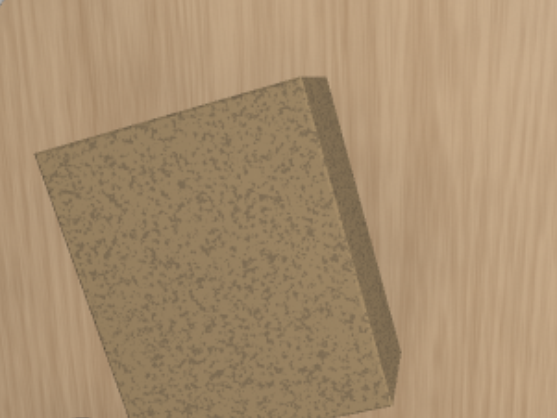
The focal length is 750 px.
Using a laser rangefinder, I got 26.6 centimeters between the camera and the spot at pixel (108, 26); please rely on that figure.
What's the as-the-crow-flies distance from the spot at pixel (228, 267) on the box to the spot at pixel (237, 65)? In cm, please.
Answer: 7.5
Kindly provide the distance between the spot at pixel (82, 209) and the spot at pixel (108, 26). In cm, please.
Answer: 7.3
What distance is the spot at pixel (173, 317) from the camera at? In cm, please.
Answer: 22.7
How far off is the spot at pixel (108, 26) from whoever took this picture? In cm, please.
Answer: 26.6
